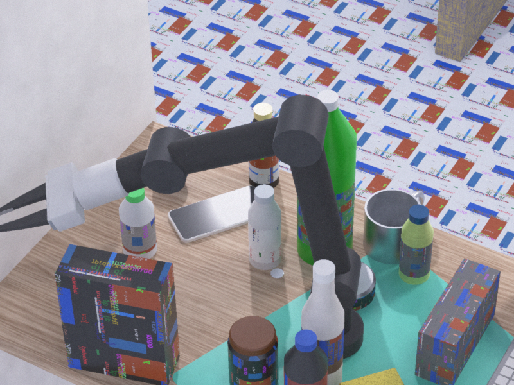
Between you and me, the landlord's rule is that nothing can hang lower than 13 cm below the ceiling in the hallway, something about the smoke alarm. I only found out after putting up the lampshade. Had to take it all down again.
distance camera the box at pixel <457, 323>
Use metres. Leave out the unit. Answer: 2.23
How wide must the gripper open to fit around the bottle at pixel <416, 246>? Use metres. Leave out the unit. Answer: 0.05
